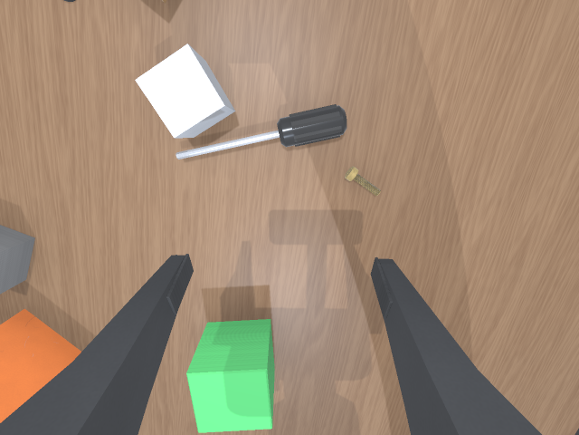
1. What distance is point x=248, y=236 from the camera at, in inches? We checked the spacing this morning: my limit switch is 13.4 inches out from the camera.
9.3 inches
